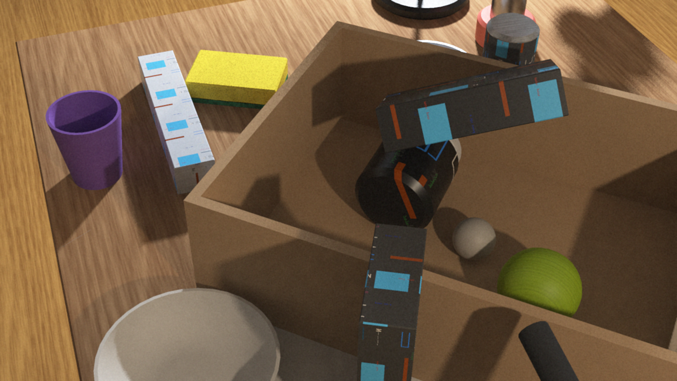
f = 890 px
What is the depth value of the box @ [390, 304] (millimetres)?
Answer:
568 millimeters
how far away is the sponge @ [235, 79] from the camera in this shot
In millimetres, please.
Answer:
1001 millimeters
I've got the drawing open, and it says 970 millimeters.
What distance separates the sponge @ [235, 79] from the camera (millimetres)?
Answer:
970 millimeters
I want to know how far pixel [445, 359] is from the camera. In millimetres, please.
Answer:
681 millimeters
